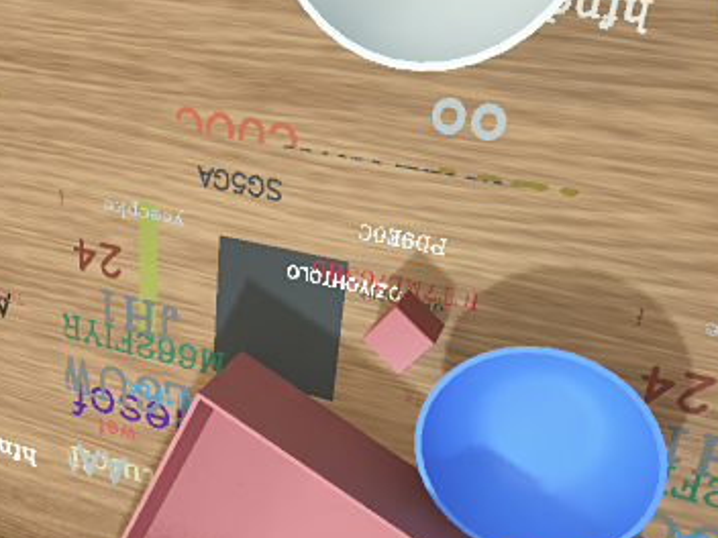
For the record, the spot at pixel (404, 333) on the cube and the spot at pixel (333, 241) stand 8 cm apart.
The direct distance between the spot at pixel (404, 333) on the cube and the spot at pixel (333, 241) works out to 8 cm.
